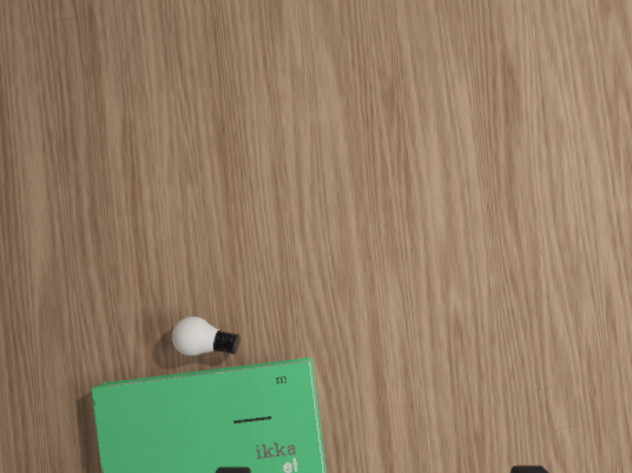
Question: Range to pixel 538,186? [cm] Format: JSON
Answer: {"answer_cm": 35.7}

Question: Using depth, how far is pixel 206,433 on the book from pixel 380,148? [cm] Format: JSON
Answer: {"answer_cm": 21.8}

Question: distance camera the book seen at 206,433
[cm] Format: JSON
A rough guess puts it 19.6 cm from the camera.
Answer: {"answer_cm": 34.9}

